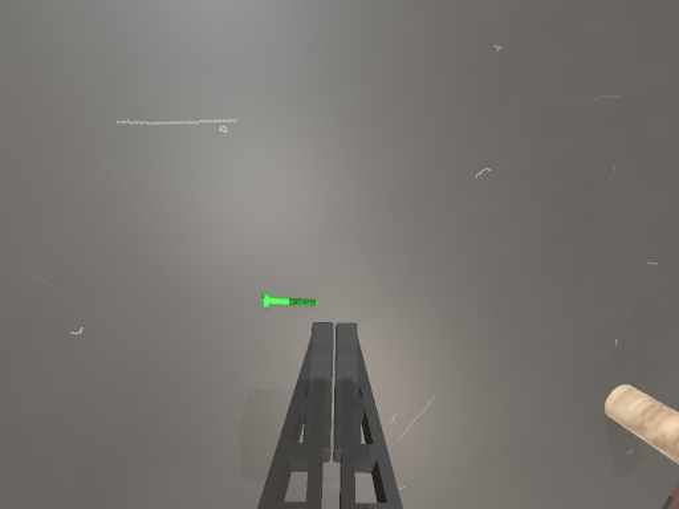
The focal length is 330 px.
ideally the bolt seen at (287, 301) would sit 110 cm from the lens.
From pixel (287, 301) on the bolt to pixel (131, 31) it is 10 cm.
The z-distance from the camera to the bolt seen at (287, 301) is 13 cm.
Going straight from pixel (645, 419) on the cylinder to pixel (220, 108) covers 27 cm.
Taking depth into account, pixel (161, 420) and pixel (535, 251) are 19 cm apart.
